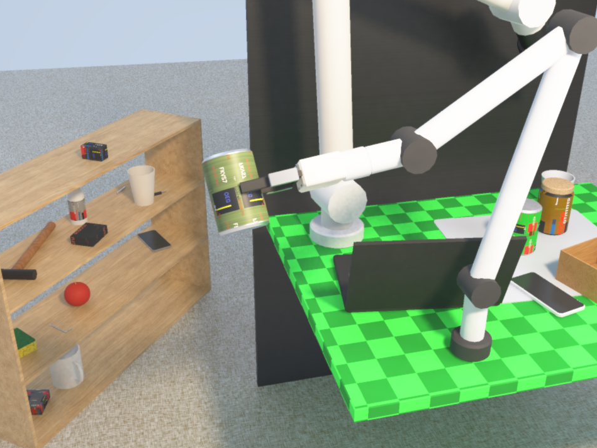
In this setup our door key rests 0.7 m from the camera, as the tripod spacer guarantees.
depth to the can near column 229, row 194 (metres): 0.961
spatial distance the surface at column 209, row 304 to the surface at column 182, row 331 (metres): 0.18
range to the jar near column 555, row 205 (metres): 1.578
